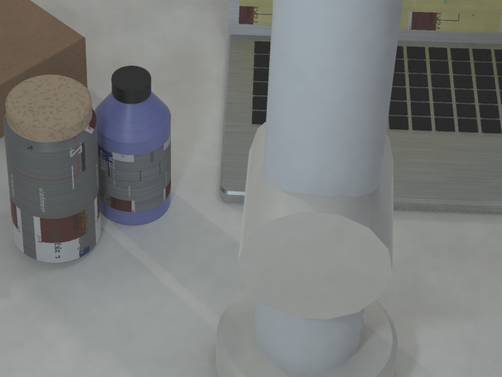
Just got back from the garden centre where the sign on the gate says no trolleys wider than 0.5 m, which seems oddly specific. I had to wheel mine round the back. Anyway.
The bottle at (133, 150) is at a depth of 1.25 m.
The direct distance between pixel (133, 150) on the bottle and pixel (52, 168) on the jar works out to 0.08 m.
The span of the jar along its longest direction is 0.15 m.
